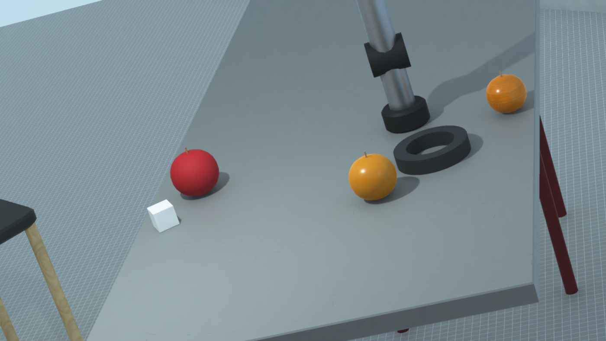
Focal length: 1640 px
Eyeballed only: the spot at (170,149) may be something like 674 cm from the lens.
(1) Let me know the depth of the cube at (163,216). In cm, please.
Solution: 254
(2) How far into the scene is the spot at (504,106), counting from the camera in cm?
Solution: 253
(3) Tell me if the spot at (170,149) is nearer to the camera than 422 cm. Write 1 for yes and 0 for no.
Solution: 0
